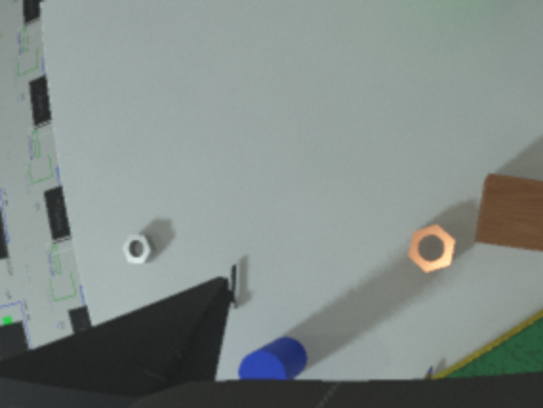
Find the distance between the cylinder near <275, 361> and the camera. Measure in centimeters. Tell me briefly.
Maybe 33 cm.

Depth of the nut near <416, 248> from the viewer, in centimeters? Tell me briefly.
About 35.3 cm from the camera.

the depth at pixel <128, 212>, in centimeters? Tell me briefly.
About 42.3 cm.

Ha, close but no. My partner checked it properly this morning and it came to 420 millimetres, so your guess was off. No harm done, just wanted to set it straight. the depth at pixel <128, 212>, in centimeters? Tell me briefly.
Depth: 42 cm.

